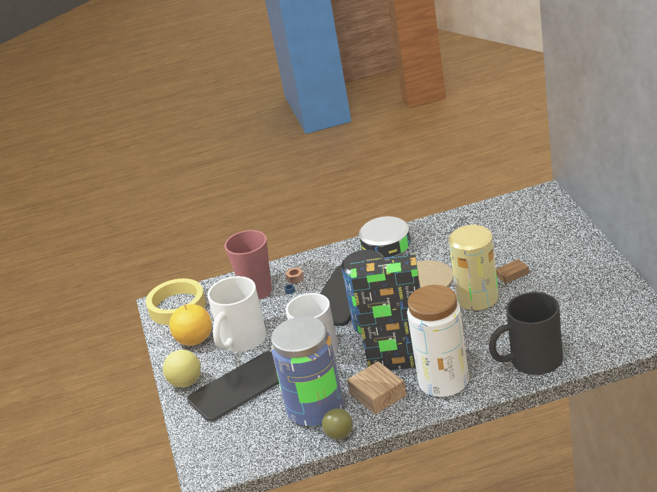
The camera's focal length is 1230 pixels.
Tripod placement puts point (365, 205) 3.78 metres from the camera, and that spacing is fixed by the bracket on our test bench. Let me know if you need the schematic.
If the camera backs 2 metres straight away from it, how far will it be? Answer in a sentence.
Going by the figure you gave, it's 5.78 metres.
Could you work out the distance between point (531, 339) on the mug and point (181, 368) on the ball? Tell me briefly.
0.52 metres
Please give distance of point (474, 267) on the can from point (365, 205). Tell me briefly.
1.94 metres
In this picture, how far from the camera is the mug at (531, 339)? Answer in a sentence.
The depth is 1.72 metres.
